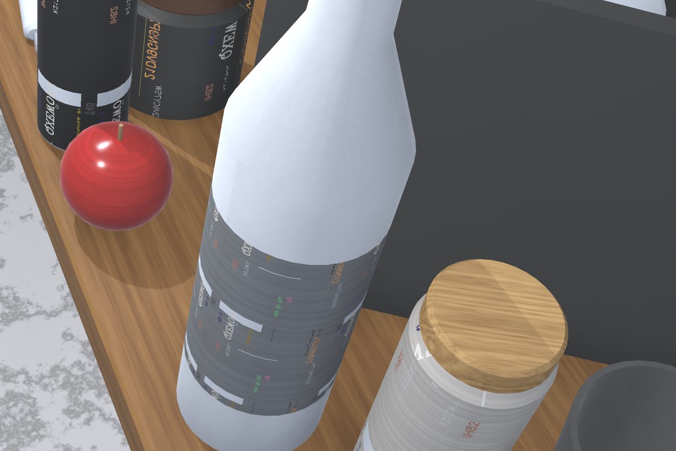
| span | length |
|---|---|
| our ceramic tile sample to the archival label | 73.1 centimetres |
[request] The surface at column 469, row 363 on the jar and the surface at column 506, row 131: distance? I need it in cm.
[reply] 13.4 centimetres
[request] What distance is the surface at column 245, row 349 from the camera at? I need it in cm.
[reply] 45.9 centimetres
